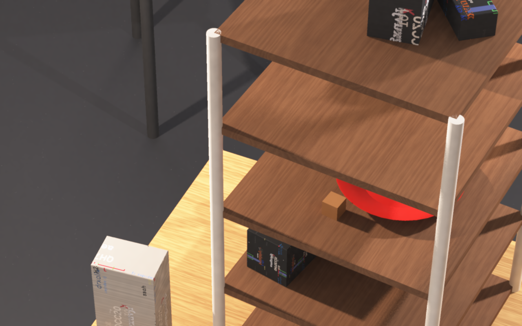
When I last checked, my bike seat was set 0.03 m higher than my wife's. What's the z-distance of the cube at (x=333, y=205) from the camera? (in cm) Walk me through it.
Physical span ≈ 3.4 cm
Opposite edges: (322, 200), (345, 211)
Apparent span = √((345 - 322)² + (211 - 200)²) = 25 px
Focal length ≈ 1590 px
Depth = focal length × physical span / apparent span = 1590 × 3.4 / 25 = 216.2 cm
